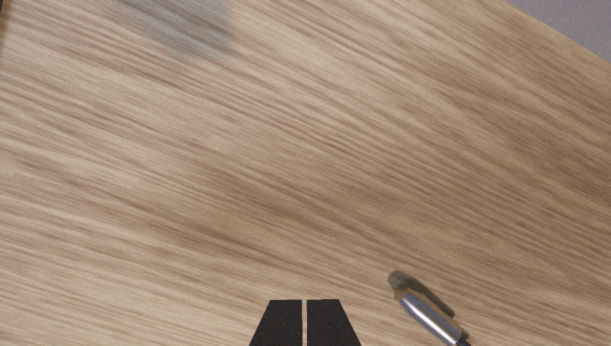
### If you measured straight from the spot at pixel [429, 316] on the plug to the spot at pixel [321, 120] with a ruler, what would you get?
approx 7.9 cm

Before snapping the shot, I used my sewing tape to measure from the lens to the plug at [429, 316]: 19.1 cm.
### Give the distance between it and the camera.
It's 19.1 cm, as stated.

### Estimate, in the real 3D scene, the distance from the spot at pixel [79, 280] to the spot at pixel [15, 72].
Straight line: 6.7 cm.

